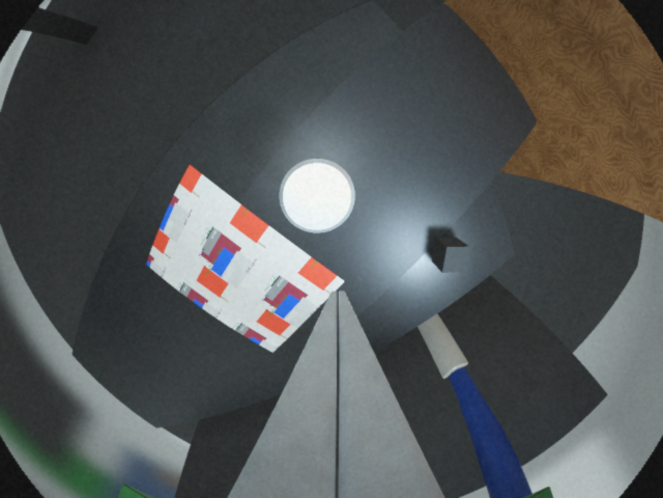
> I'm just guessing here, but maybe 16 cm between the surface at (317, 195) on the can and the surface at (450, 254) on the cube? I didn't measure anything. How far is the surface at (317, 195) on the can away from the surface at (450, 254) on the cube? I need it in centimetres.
22.3 cm
